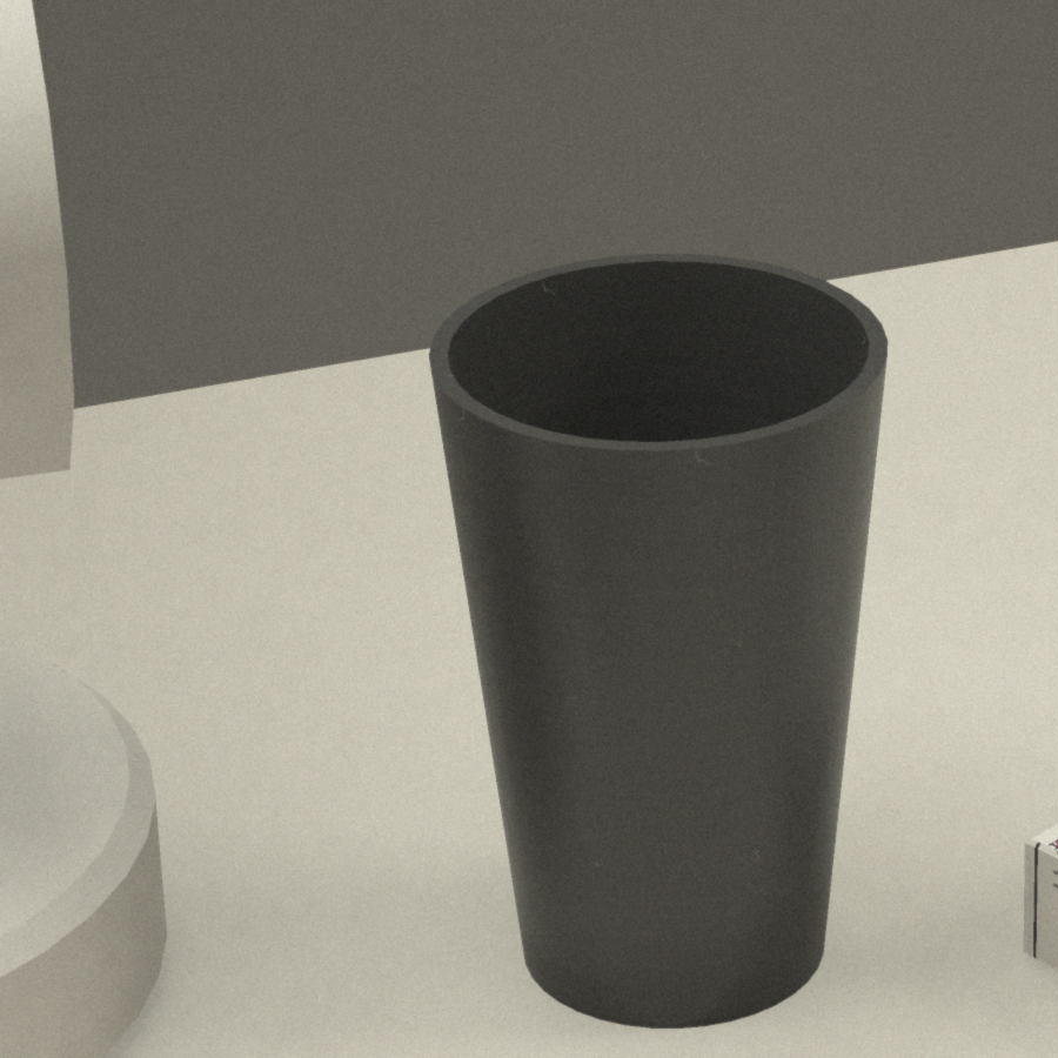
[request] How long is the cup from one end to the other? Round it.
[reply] 13 centimetres
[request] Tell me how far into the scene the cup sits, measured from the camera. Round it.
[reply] 75 centimetres
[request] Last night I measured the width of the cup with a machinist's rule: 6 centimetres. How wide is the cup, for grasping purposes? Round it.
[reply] 6 centimetres
